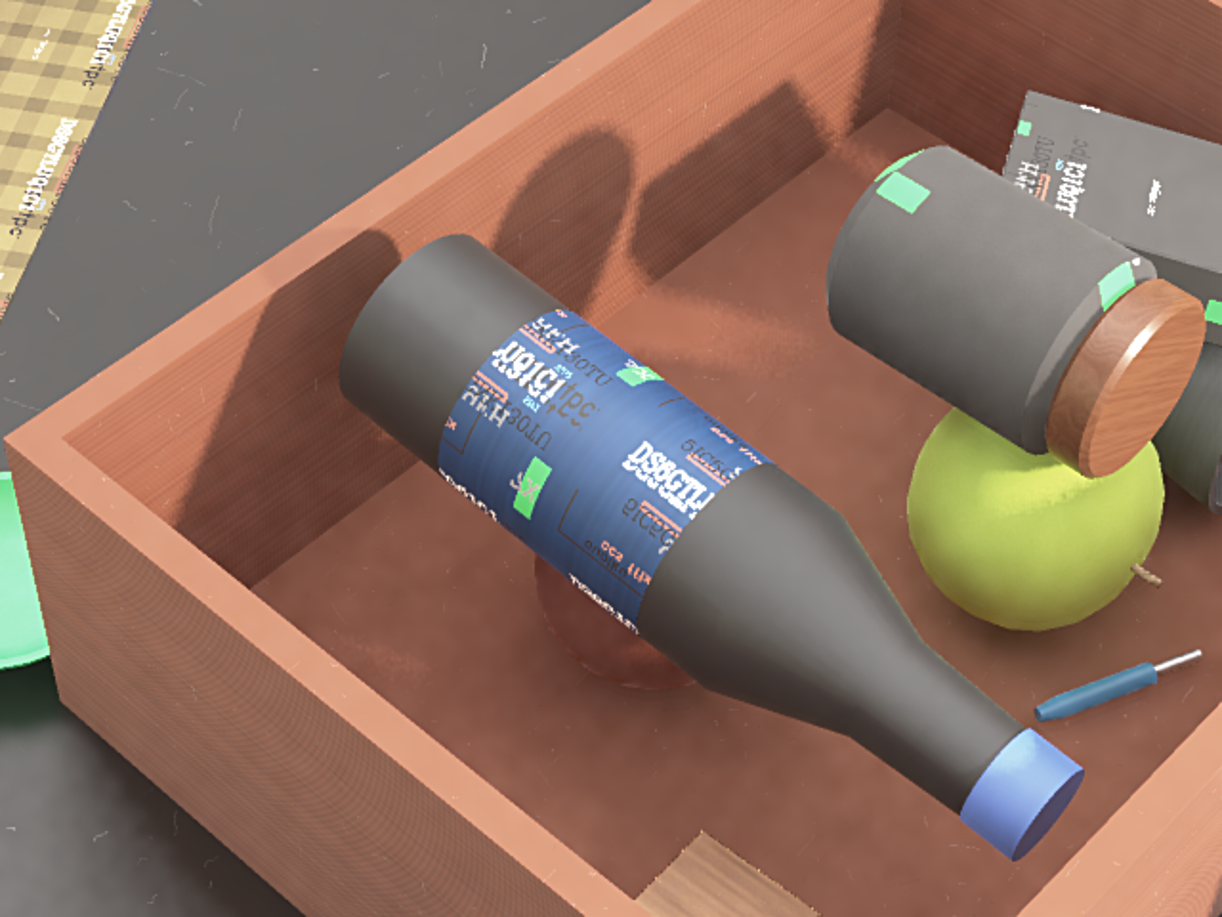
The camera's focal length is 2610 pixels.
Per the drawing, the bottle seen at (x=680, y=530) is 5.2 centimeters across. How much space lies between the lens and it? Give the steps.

Actual size ≈ 5.2 cm (your figure)
Opposite edges: (649, 643), (780, 470)
Apparent size = √((780 − 649)² + (643 − 470)²) = 217 px
Depth = focal length × actual size ÷ apparent size = 2610 × 5.2 ÷ 217 = 62.5 cm
